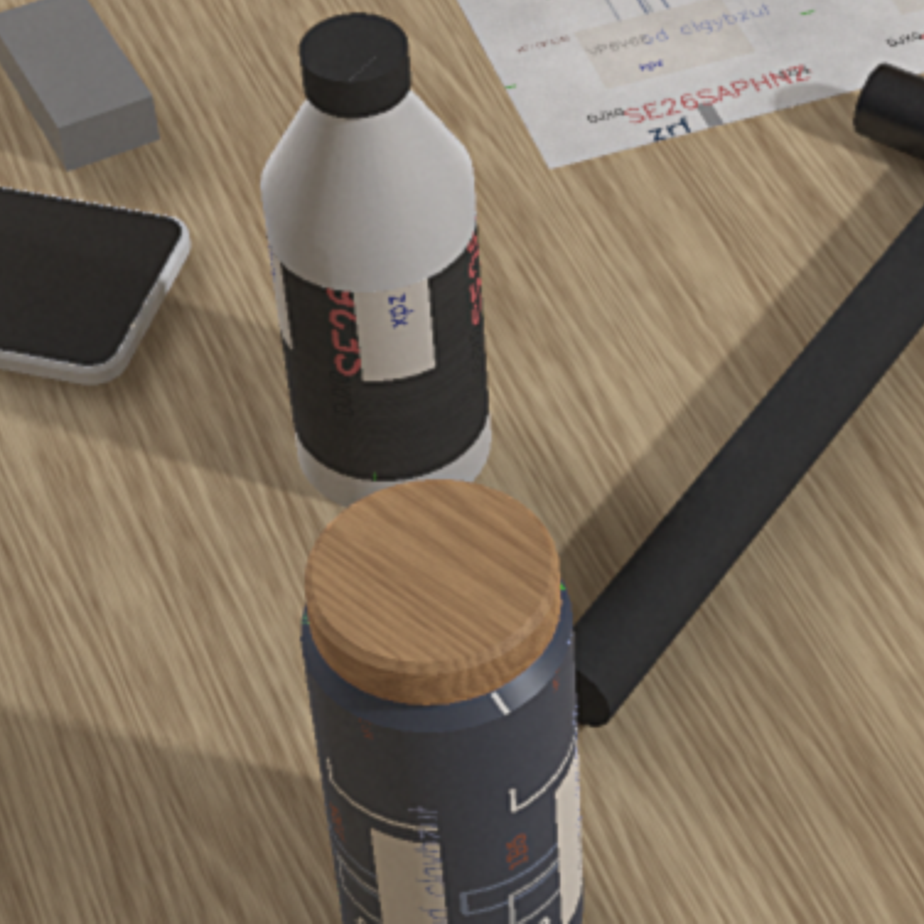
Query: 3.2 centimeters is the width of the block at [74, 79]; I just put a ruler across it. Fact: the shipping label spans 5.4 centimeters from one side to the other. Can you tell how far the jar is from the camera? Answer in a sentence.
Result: That's 53.5 centimeters.
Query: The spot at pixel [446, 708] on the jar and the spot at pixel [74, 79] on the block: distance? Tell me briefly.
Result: Straight line: 33.7 centimeters.
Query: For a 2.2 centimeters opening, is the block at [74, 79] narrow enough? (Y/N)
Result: N
